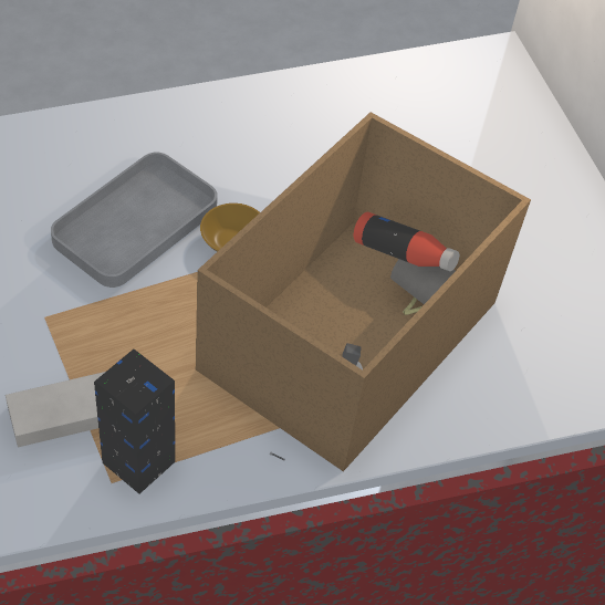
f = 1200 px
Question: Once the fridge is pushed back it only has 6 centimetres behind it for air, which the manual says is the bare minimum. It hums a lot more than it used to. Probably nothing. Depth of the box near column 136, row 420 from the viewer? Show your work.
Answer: Physical size ≈ 9.5 cm
Opposite edges: (98, 421), (174, 421)
Apparent size = 174 - 98 = 76 px
Distance from the camera = focal length * physical size / apparent size = 1200 * 9.5 / 76 = 150.0 cm
